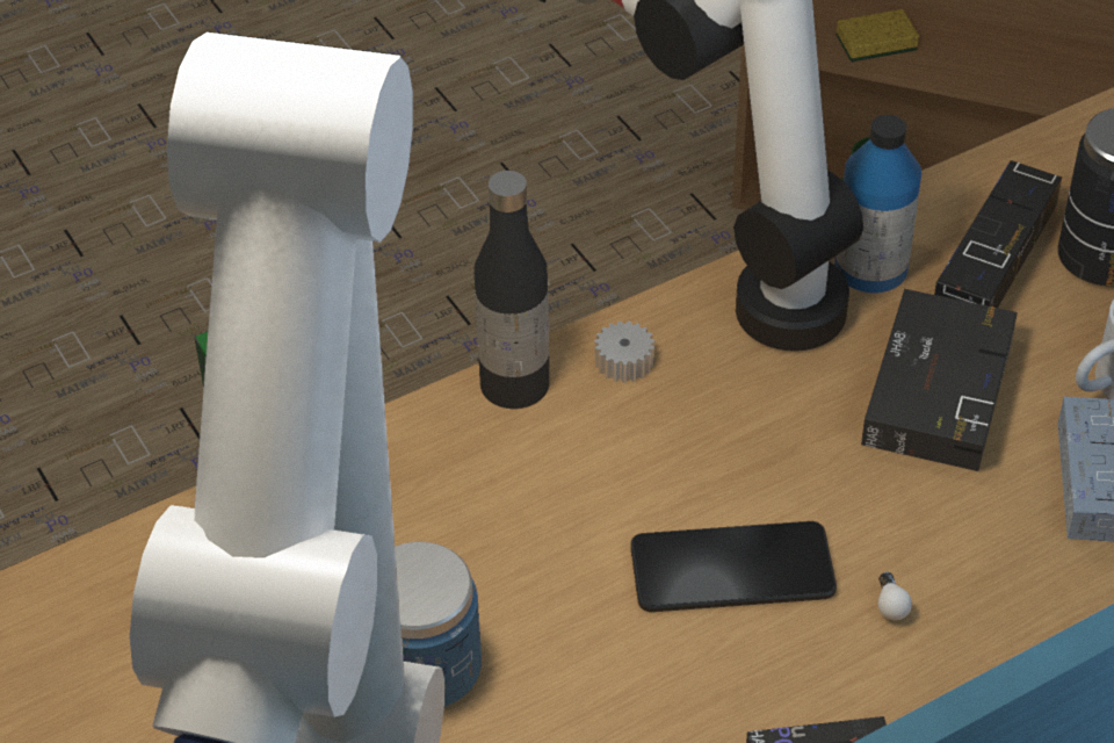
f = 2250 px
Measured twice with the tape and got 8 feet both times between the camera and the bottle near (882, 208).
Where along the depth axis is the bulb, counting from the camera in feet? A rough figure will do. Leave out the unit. 7
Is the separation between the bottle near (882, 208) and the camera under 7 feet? no
